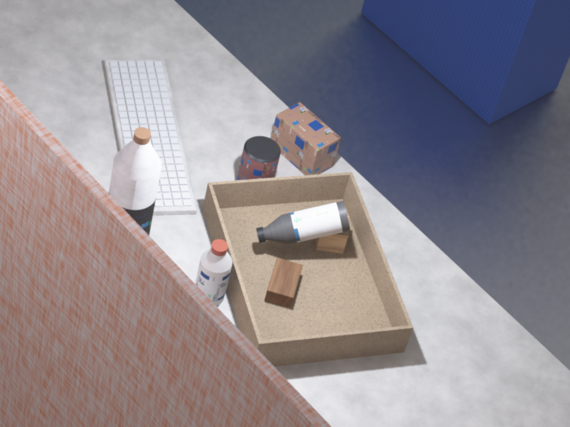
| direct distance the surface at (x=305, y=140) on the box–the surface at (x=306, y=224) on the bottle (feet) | 0.8 |
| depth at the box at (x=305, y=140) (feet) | 11 |
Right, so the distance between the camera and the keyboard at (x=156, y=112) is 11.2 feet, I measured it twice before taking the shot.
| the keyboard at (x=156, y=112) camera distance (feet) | 11.2 |
